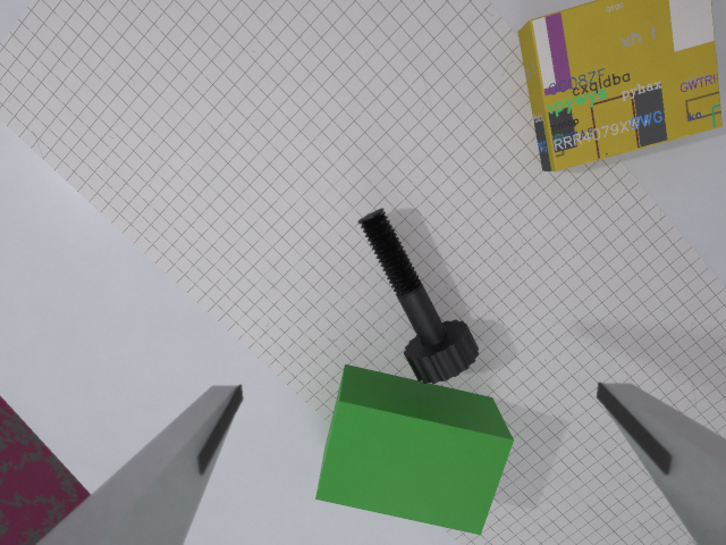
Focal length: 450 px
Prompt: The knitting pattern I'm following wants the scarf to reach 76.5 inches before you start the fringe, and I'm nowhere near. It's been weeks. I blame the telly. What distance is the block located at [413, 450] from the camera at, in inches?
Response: 9.3 inches

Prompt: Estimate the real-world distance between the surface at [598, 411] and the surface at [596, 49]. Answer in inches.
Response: 8 inches

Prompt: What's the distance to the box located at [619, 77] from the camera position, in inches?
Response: 8.4 inches

